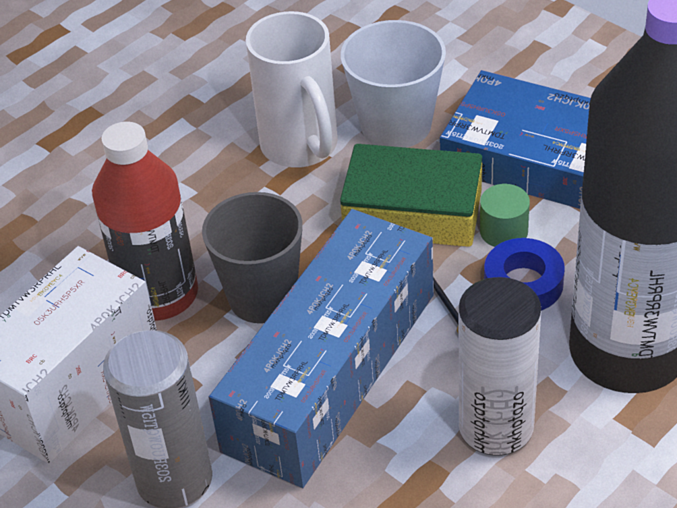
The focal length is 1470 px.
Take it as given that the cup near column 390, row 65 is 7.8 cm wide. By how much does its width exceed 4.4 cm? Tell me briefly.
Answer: Going by the figure you gave, it's 3.4 cm.
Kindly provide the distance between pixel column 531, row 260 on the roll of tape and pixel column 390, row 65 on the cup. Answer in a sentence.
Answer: The vector from pixel column 531, row 260 on the roll of tape to pixel column 390, row 65 on the cup has a length of 23.4 cm.
